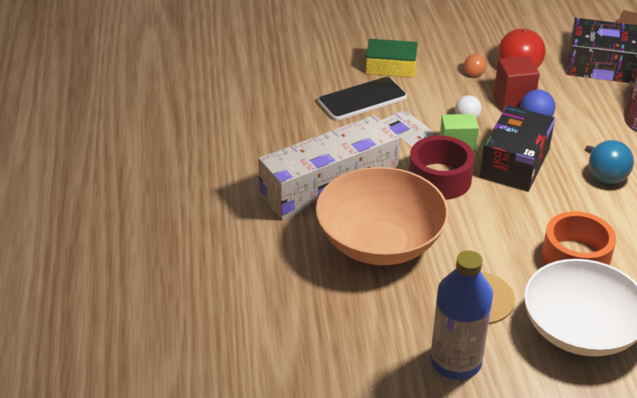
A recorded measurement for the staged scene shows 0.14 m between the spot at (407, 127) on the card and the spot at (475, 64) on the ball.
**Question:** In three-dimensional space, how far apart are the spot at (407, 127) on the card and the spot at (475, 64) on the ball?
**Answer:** 0.14 m

